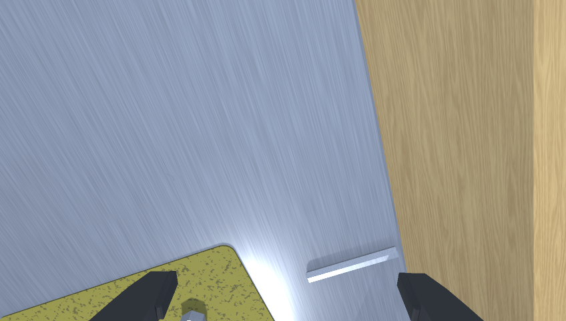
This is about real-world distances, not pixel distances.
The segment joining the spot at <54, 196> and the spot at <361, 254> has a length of 23cm.
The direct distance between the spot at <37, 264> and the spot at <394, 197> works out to 91cm.
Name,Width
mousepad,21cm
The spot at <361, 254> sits 26cm from the camera.
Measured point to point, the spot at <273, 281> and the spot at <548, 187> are 106cm apart.
